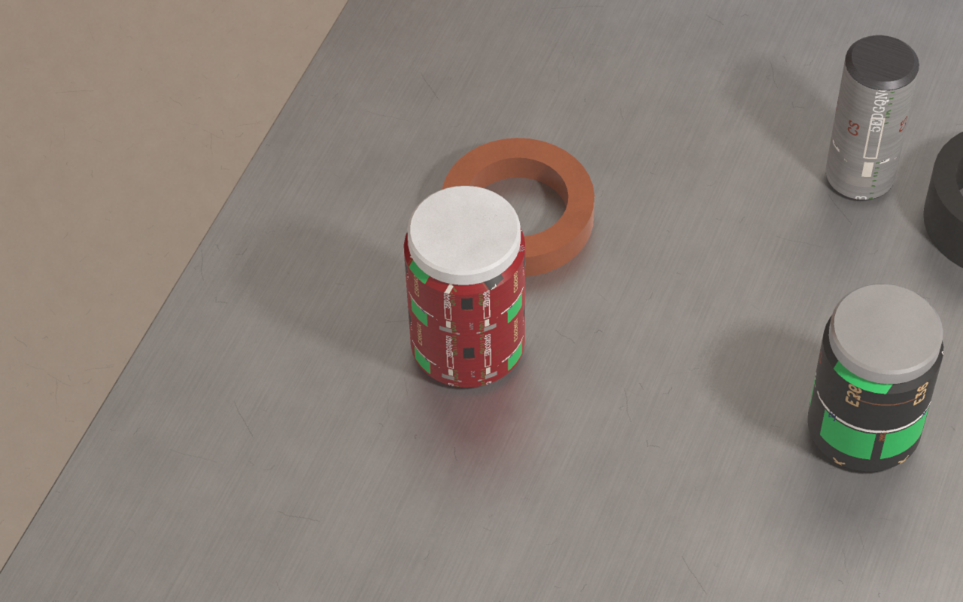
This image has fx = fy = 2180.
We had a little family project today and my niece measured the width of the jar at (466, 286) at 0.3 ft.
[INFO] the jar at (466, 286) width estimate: 0.3 ft.
